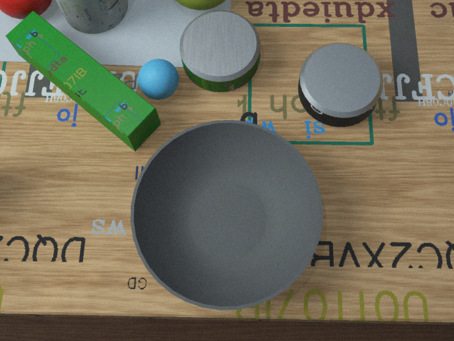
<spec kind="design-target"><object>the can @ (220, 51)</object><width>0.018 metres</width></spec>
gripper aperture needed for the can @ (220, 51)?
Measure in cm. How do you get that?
Distance ≈ 65.9 cm
Edge pixels: (179, 51), (259, 51)
Span in pixels = 259 − 179 = 80 px
Focal length ≈ 630 px
Real span = distance × span in pixels / focal length = 65.9 × 80 / 630 = 8.4 cm
